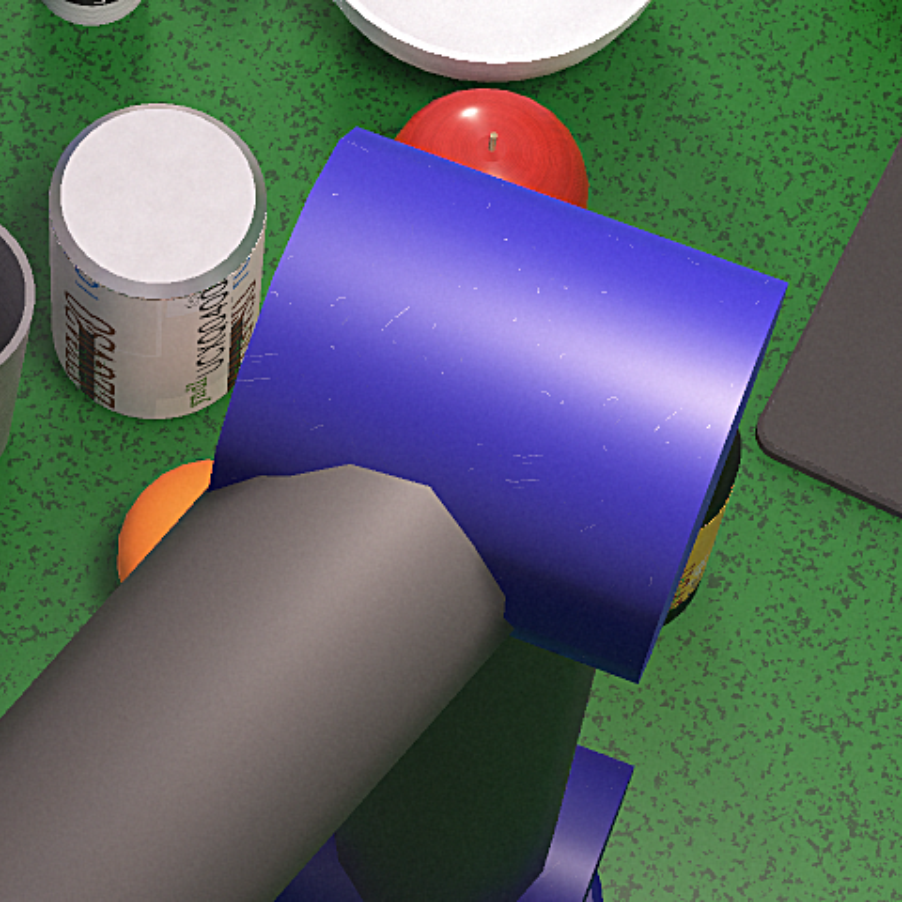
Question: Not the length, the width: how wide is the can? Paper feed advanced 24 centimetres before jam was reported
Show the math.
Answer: Depth ≈ 149.4 cm
Edge pixels: (51, 261), (262, 261)
Size in pixels = 262 - 51 = 211 px
Focal length ≈ 4400 px
Physical size = depth * size in pixels / focal length = 149.4 * 211 / 4400 = 7.2 cm
